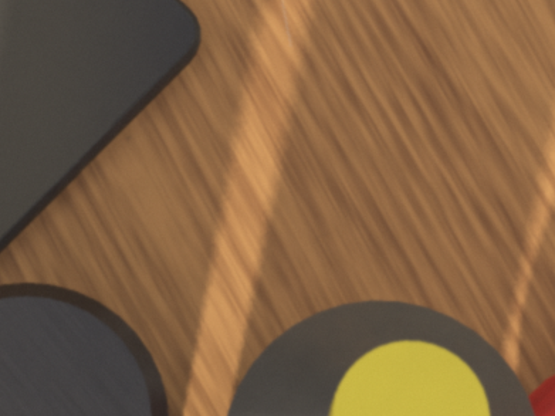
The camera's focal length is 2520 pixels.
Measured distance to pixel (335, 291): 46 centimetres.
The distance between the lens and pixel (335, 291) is 46 centimetres.
